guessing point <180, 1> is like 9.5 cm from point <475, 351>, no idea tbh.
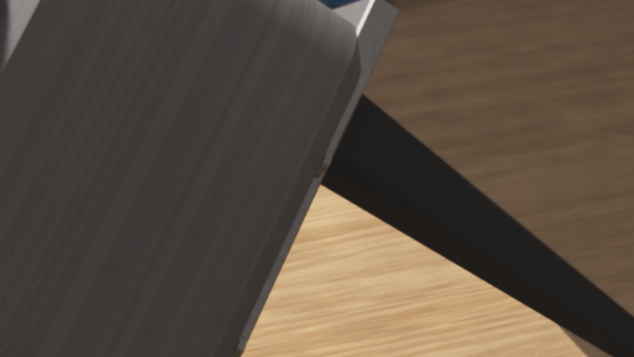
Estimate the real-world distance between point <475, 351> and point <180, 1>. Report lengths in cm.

I'd say 35.5 cm.

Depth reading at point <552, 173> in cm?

249 cm.

